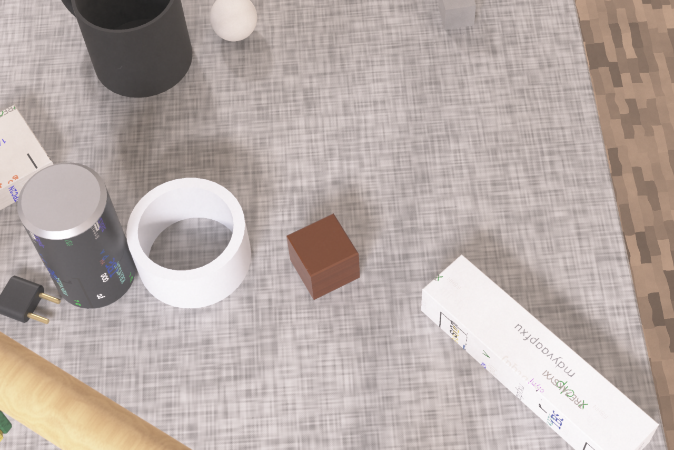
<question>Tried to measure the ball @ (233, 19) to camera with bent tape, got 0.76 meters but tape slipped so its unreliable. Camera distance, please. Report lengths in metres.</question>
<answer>1.06</answer>
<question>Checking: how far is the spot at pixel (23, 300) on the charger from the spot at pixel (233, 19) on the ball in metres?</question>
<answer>0.309</answer>
